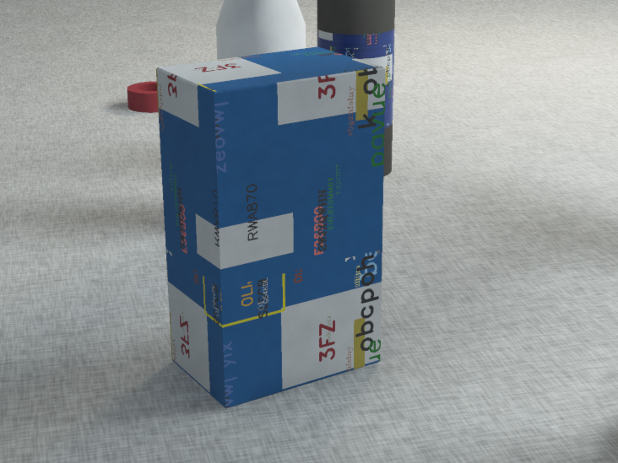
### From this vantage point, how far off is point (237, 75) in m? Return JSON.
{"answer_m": 0.519}

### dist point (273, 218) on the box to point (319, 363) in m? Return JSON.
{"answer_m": 0.087}

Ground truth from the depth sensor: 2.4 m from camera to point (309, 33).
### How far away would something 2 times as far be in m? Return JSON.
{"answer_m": 4.8}

